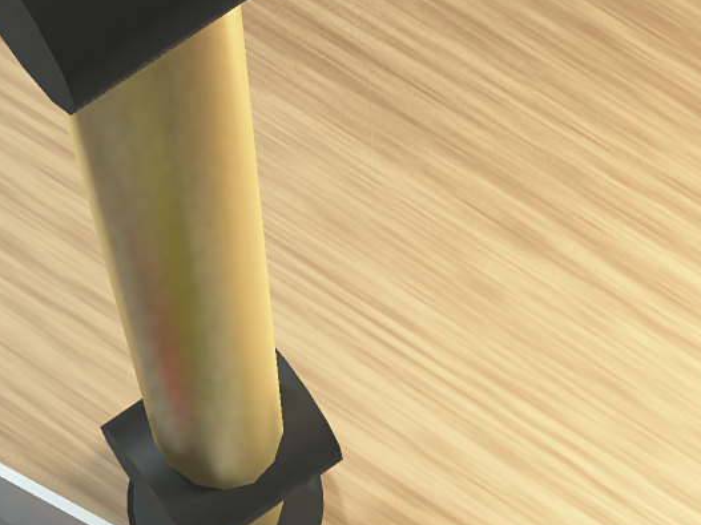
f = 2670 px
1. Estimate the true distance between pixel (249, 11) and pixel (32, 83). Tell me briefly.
That's roughly 14.6 cm.
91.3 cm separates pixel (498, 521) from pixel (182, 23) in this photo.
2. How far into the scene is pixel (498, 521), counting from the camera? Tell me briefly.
The camera is 174.9 cm from pixel (498, 521).
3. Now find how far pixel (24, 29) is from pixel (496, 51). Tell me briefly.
It comes to 98.8 cm.
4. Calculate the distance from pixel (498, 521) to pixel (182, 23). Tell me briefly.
91.3 cm, as you mentioned.
